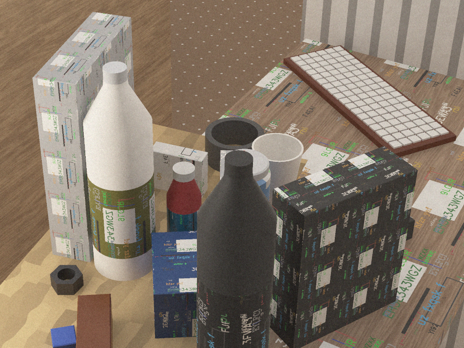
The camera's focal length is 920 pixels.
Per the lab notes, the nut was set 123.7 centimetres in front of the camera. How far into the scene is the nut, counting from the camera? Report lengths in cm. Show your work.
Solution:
Depth = 123.7 cm (your figure)
No estimate is needed, so the answer is 123.7 cm.
